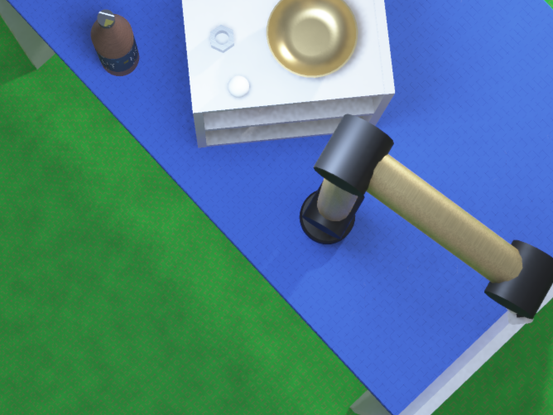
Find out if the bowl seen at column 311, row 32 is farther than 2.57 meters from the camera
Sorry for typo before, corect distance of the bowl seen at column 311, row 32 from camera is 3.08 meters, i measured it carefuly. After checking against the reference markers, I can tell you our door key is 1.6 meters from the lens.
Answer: Yes.
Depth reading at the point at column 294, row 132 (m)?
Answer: Depth: 3.54 meters.
